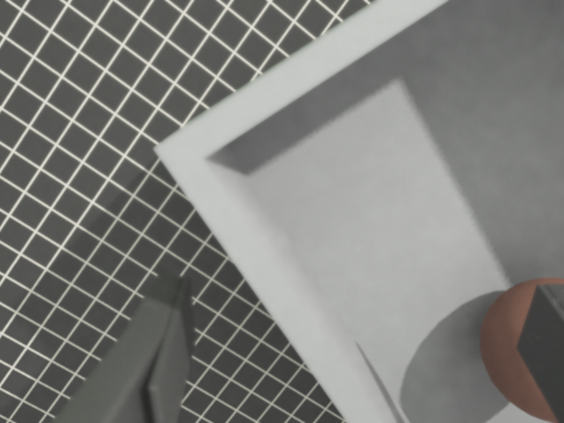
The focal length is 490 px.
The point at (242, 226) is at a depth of 7.5 cm.
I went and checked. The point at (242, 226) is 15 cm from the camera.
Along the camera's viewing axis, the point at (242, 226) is 15 cm out.
